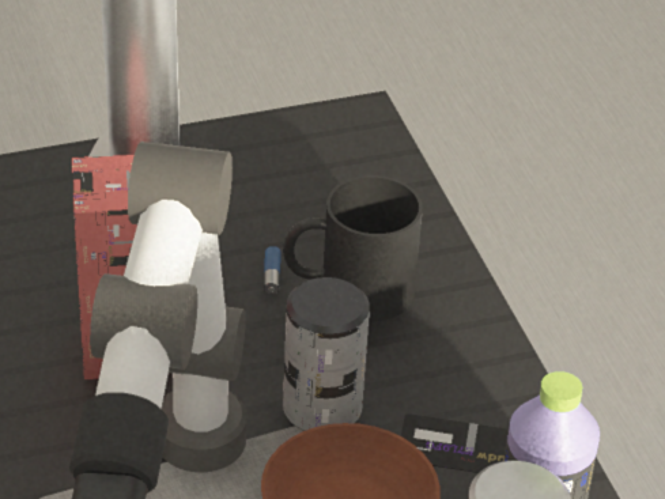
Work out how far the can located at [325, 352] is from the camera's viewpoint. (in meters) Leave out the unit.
1.55
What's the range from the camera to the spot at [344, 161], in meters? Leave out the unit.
1.9
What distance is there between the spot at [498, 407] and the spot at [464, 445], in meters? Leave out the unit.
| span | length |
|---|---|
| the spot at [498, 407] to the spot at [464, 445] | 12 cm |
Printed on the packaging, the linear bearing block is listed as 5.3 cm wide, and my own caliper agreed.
0.12
